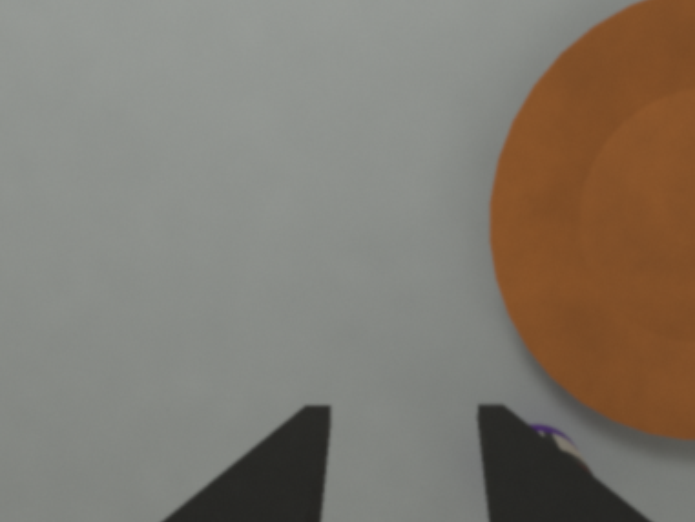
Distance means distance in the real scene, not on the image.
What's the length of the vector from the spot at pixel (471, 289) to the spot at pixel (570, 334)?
66 millimetres.
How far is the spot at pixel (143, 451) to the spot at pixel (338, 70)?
267 millimetres.
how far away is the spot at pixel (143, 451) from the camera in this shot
574 millimetres.
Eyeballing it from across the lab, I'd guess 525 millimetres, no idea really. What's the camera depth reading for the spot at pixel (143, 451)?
574 millimetres.
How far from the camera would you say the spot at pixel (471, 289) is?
551 millimetres.
